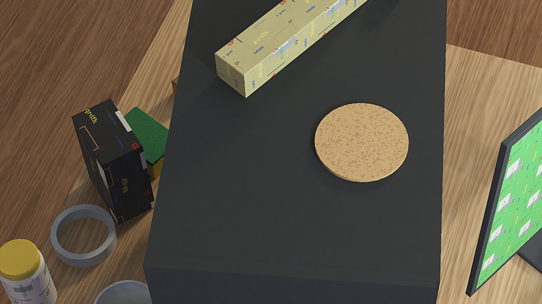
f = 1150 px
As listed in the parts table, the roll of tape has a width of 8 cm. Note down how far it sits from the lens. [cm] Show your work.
Real size = 8.0 cm, as given
Edge pixels: (53, 245), (114, 225)
Apparent size = √((114 − 53)² + (245 − 225)²) = 64 px
Depth = focal length × real size ÷ apparent size = 1150 × 8.0 ÷ 64 = 143.8 cm
